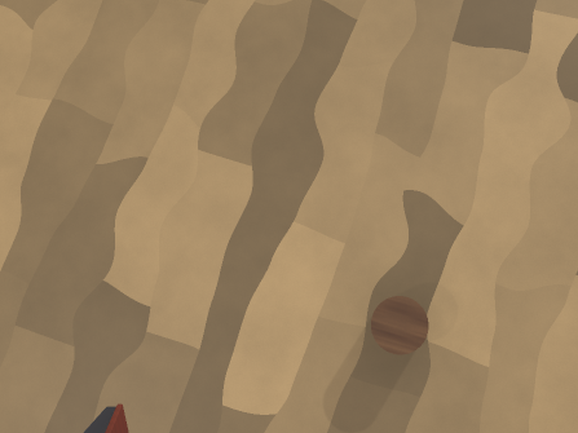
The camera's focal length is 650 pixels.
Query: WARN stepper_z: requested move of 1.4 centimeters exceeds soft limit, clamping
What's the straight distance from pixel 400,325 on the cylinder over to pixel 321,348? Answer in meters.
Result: Just about 0.065m.
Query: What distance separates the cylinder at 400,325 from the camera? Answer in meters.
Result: It's 0.43m away.
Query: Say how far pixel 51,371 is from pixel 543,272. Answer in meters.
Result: Looks like 0.362m.
